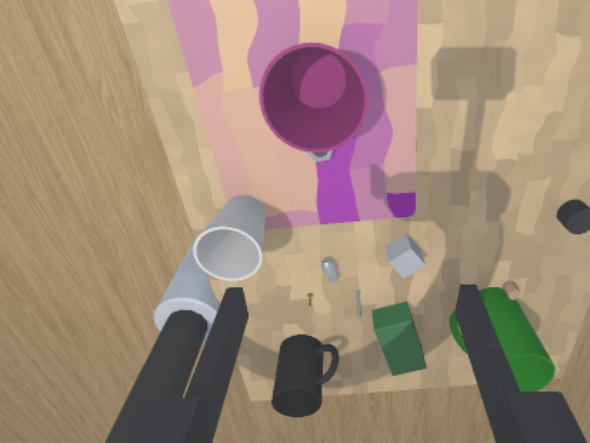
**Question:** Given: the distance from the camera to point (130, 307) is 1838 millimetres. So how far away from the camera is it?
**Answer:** It's 1838 millimetres.

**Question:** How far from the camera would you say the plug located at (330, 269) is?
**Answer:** The depth is 474 millimetres.

